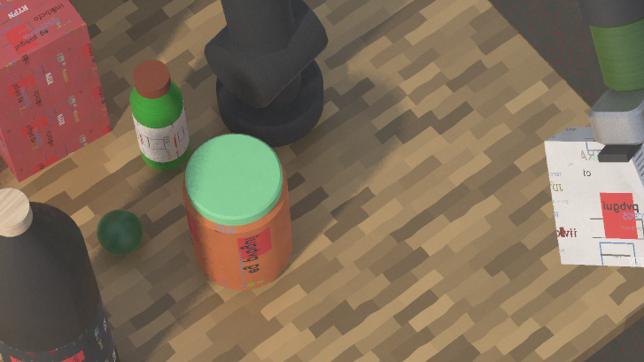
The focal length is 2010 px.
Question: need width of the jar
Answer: Roughly 0.08 m

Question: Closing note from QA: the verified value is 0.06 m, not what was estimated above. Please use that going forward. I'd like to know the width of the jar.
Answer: 0.06 m

